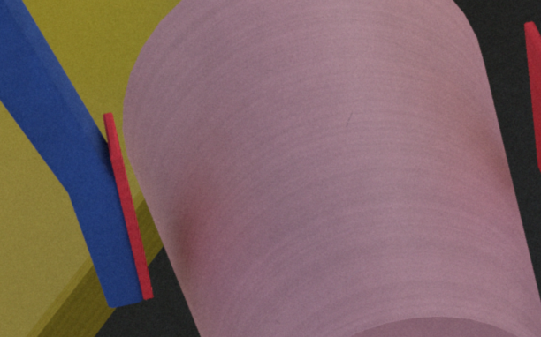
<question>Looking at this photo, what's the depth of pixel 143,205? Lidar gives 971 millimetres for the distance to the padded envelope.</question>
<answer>Approx. 731 millimetres.</answer>
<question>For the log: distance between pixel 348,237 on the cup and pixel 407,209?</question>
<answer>Approx. 12 millimetres.</answer>
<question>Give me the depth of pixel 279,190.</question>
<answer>Approx. 374 millimetres.</answer>
